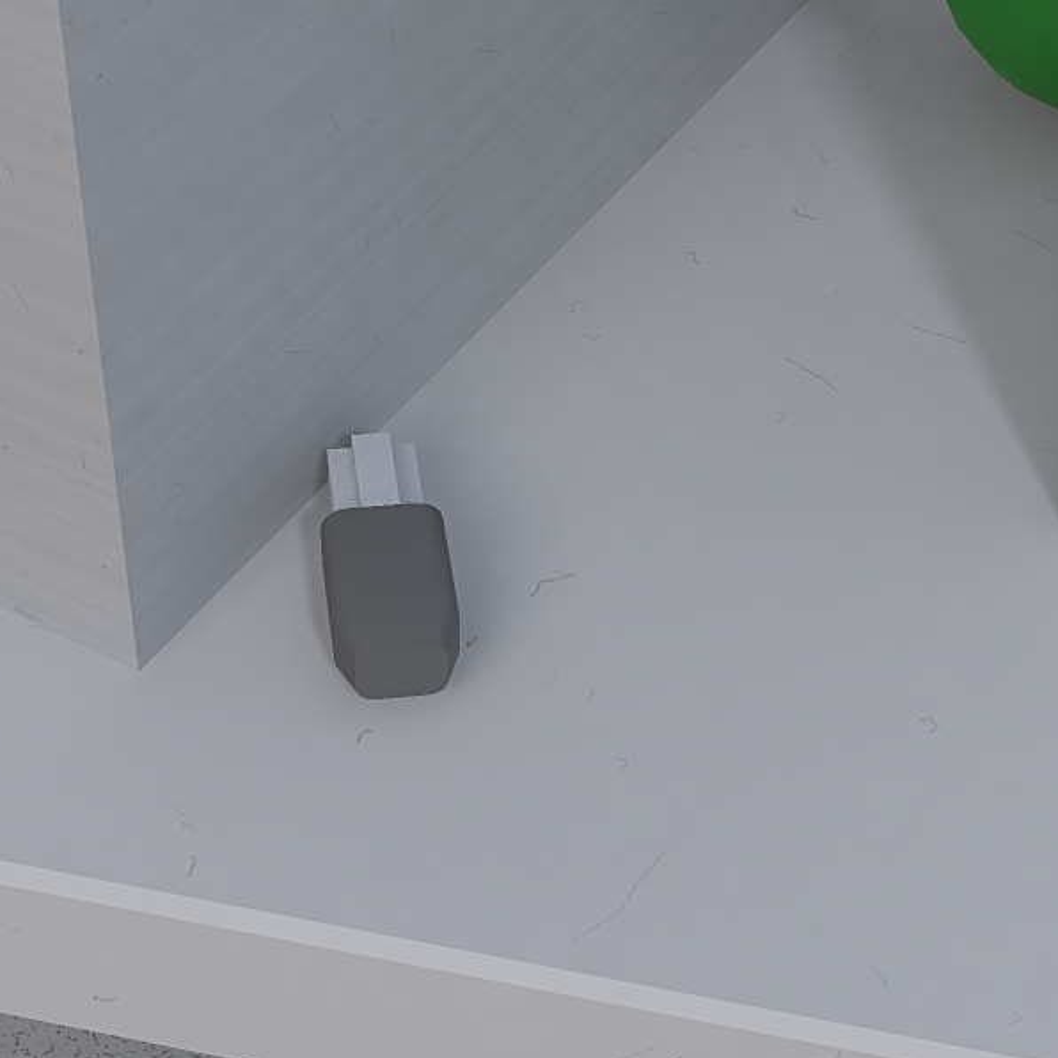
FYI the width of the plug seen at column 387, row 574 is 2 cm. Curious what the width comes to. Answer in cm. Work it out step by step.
Physical span = 2.0 cm (as stated)
Answer: 2.0 cm
